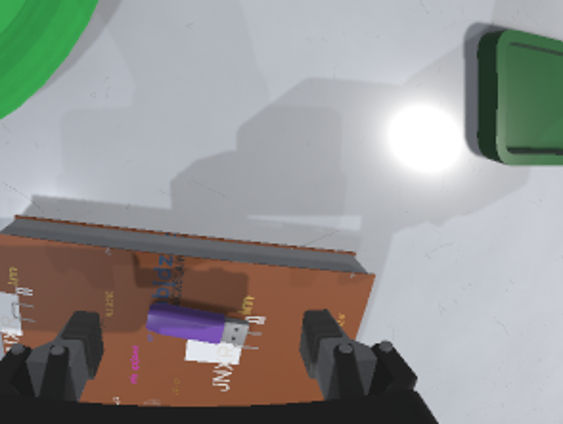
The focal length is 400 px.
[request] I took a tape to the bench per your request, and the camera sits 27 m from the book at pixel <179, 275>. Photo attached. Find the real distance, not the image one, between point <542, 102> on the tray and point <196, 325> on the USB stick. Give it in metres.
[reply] 0.248 m
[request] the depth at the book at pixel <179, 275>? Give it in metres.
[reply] That 27 m doesn't fit this picture. I'd estimate 0.178 m.
